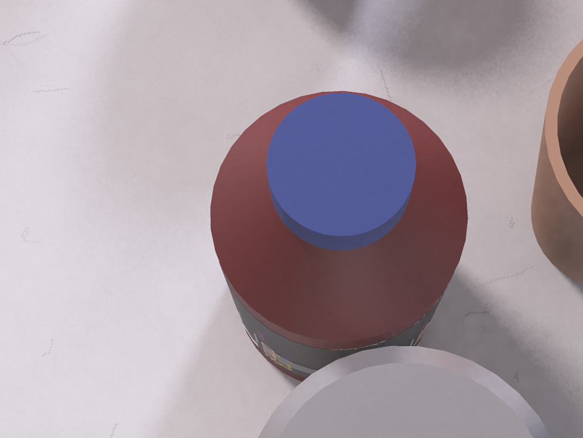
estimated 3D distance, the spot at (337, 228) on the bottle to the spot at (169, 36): 17.1 cm.
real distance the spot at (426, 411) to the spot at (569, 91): 10.9 cm.
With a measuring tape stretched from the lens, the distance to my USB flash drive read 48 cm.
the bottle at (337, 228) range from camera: 25.4 cm.
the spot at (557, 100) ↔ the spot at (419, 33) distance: 10.2 cm.
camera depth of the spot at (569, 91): 32.6 cm.
